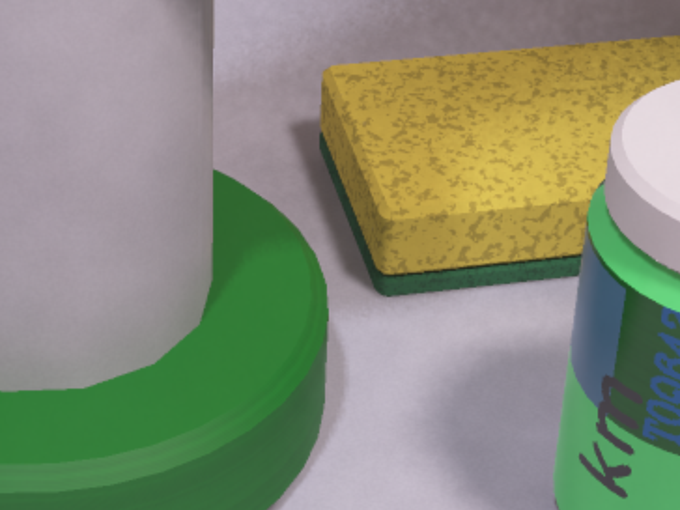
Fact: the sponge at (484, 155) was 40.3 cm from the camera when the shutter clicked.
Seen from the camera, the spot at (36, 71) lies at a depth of 30 cm.
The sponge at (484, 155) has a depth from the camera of 40.3 cm.
